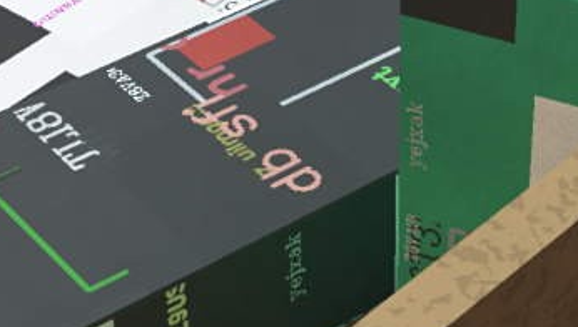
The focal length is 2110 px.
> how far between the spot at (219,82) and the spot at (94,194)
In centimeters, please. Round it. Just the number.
5
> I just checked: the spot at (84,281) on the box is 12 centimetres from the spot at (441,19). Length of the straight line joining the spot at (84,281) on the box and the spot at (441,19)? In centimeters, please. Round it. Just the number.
12
